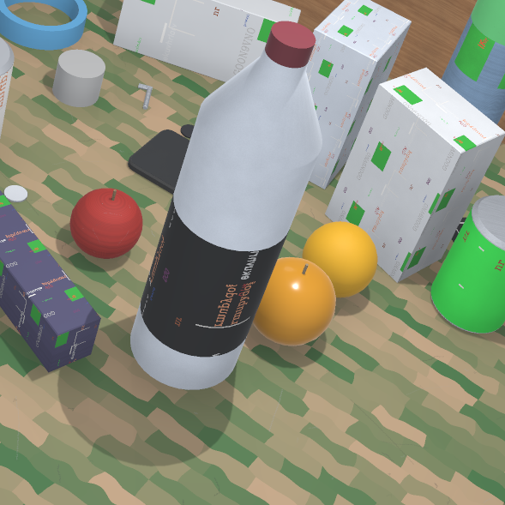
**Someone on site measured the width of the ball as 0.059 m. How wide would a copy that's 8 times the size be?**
0.472 m

